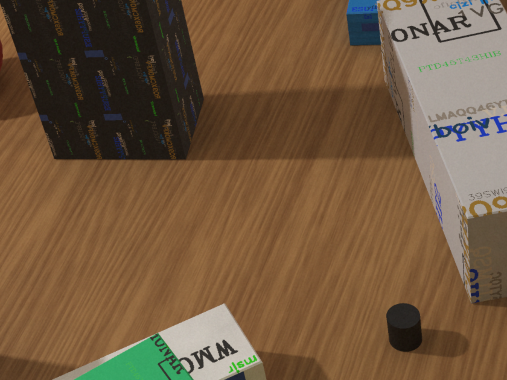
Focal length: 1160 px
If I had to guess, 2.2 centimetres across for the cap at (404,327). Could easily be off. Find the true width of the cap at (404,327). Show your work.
Distance from the camera: about 59.4 cm
Edge pixels: (387, 329), (421, 325)
Span in pixels = sqrt((421 - 387)^2 + (329 - 325)^2) = 34 px
True span = distance from the camera * span in pixels / focal length = 59.4 * 34 / 1160 = 1.7 cm
